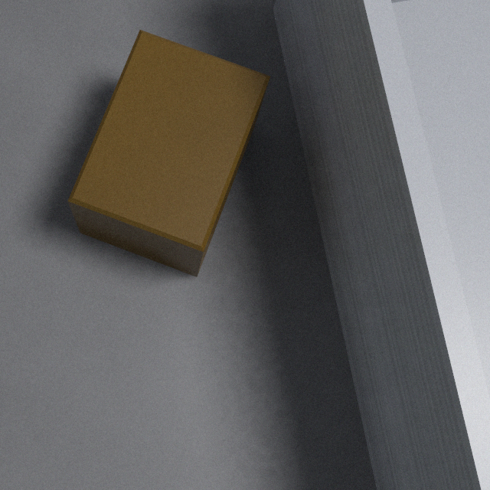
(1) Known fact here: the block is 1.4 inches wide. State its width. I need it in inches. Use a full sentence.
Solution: The width across the block works out to 1.4 inches.
